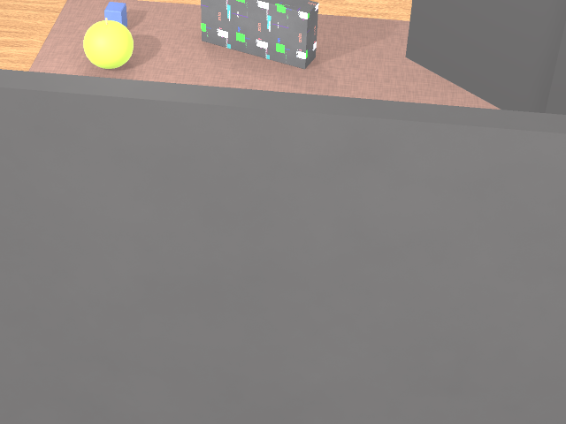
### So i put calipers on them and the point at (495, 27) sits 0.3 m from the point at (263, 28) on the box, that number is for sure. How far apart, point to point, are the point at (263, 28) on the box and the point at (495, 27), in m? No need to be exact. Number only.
0.3

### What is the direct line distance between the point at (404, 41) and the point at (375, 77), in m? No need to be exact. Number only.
0.1

